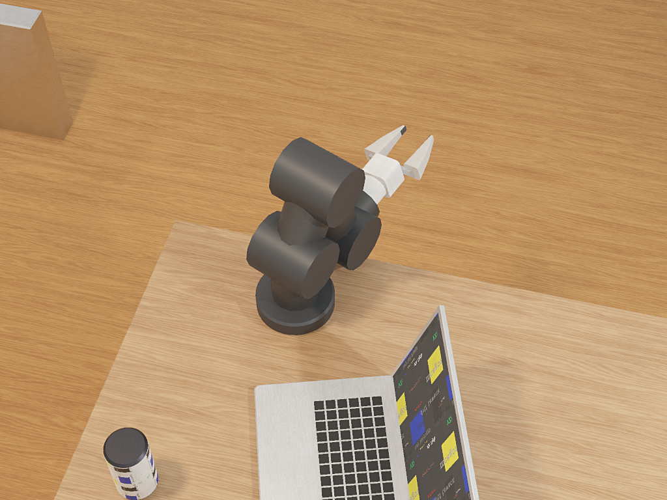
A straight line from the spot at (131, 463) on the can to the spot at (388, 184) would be 0.67 metres long.
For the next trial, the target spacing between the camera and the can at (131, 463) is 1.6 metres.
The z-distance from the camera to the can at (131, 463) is 1.56 metres.
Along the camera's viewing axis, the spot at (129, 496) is 1.64 metres out.
